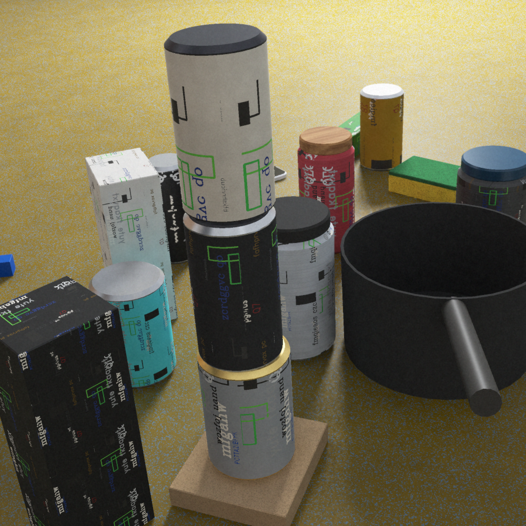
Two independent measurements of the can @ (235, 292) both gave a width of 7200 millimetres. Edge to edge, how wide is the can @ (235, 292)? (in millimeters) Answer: I think there's been a mix-up: it looks like 64 millimetres, not 7200 millimetres.
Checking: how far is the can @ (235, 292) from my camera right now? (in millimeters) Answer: Roughly 557 millimetres
